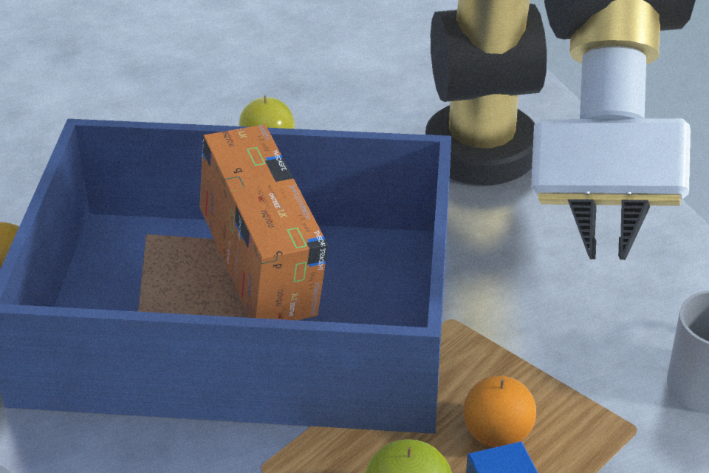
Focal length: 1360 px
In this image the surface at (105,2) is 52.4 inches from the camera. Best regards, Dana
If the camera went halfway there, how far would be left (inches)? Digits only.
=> 26.2
